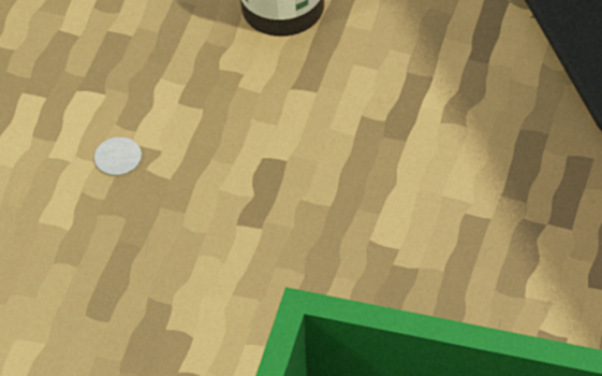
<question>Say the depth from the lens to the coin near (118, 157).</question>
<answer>The scene depth at the coin near (118, 157) is 1.187 m.</answer>
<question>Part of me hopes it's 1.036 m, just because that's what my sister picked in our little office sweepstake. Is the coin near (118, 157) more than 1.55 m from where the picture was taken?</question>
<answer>No.</answer>
